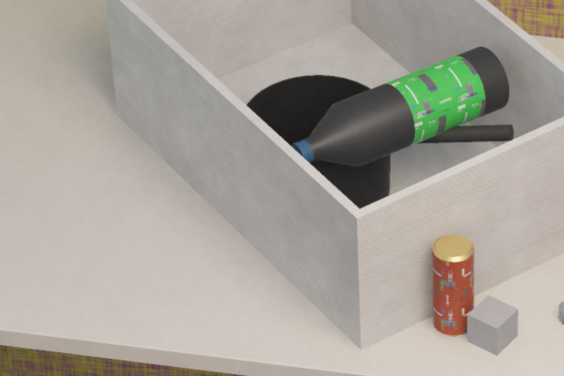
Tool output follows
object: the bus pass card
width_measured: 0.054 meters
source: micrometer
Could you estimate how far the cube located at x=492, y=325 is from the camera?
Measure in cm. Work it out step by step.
True size ~ 7.1 cm
Edges: (468, 314), (516, 336)
Size in pixels = sqrt((516 - 468)**2 + (336 - 314)**2) = 53 px
Focal length ~ 2930 px
Depth = focal length * true size / size in pixels = 2930 * 7.1 / 53 = 392.5 cm
